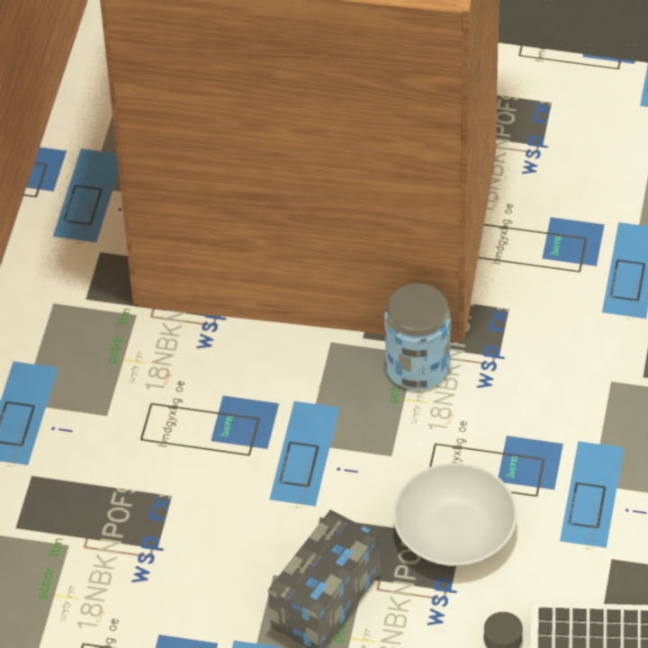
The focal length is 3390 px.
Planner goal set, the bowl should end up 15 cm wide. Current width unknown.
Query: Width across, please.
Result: Probably around 14 cm.
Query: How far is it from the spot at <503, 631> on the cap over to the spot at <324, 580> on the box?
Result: It comes to 21 cm.
